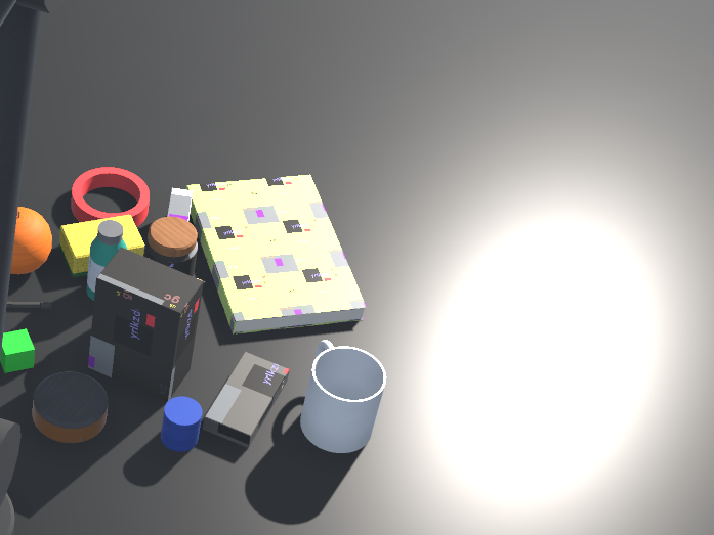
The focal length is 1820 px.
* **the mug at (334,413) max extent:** 0.12 m
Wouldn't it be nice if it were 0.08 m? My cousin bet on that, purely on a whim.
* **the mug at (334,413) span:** 0.12 m
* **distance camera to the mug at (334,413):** 2.04 m
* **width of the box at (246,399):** 0.06 m
